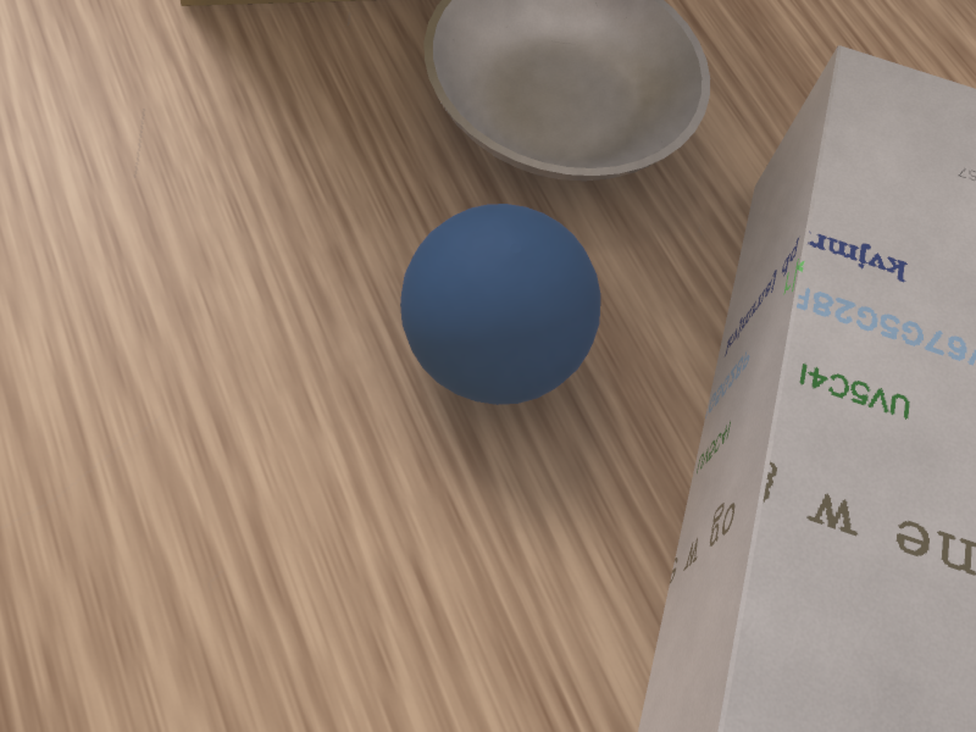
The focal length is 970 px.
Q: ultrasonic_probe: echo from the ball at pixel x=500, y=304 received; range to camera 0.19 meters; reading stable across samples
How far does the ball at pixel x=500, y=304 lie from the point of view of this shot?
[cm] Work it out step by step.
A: Depth ≈ 19.0 cm, as given
No estimate is needed, so the answer is 19.0 cm.
